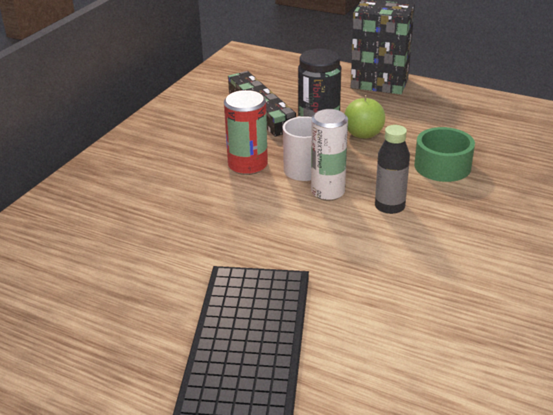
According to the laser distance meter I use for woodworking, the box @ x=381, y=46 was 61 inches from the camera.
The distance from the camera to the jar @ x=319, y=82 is 53 inches.
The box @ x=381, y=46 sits 61 inches from the camera.
